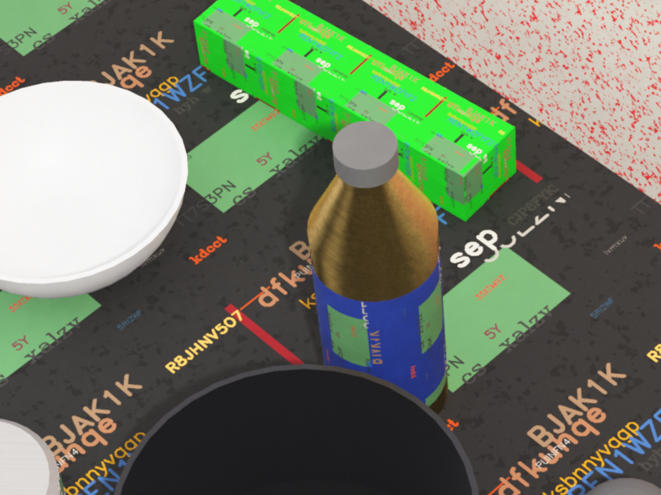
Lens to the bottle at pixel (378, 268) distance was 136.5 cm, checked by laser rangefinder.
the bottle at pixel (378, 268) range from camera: 136.5 cm
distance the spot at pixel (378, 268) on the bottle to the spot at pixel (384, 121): 25.5 cm
